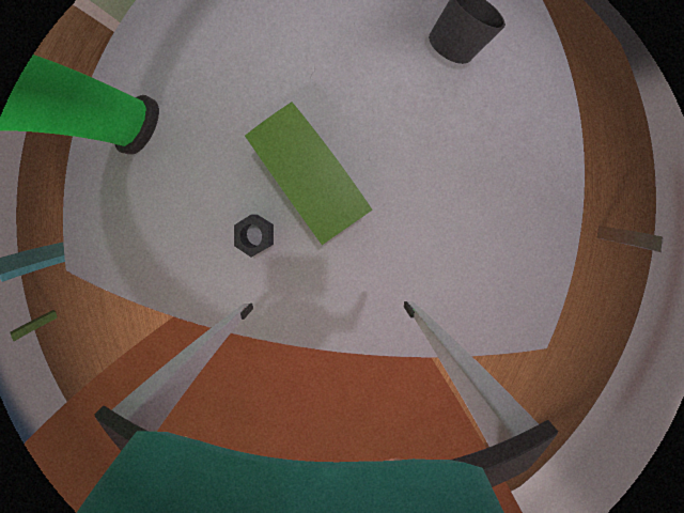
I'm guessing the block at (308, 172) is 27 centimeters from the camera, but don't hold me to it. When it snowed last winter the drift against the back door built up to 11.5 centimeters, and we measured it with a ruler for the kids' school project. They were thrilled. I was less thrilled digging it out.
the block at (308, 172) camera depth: 18.9 centimeters
